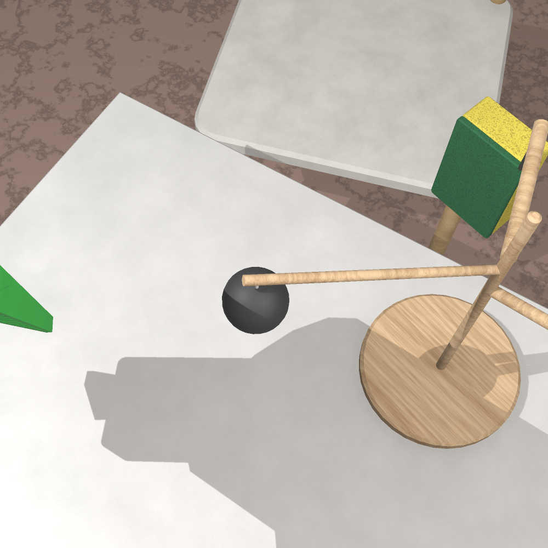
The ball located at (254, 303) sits 47 centimetres from the camera.
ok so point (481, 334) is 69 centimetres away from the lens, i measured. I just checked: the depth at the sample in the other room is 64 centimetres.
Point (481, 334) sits 69 centimetres from the camera.
